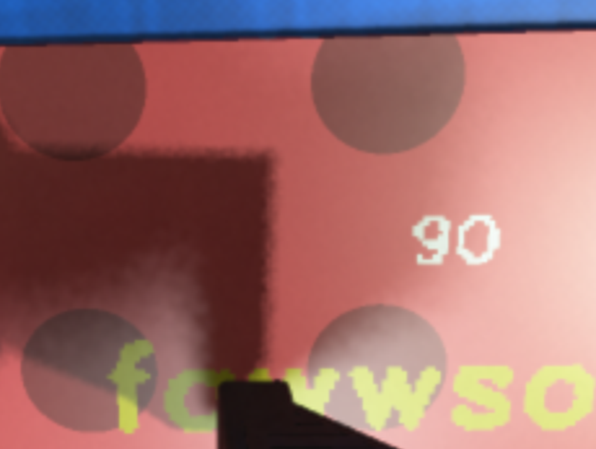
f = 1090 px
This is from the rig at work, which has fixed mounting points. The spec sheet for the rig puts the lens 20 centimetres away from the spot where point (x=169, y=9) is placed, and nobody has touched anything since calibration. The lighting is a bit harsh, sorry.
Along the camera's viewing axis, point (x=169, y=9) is 20 centimetres out.
